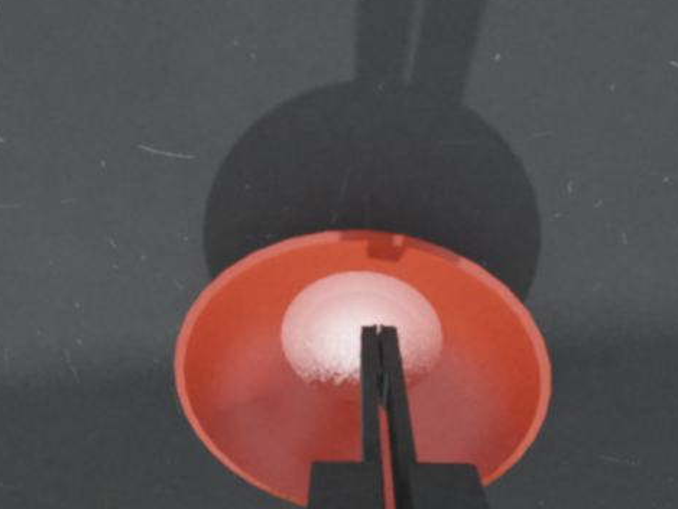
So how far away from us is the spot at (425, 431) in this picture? 16.9 cm or so.
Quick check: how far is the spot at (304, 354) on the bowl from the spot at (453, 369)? Roughly 6.5 cm in a straight line.
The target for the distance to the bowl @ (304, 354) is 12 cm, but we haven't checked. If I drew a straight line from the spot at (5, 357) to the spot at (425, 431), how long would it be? Estimated: 20.7 cm.
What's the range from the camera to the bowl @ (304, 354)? Roughly 17 cm from the viewpoint.
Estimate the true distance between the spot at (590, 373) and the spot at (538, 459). approx 5.8 cm
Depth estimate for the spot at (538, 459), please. 19.1 cm or so.
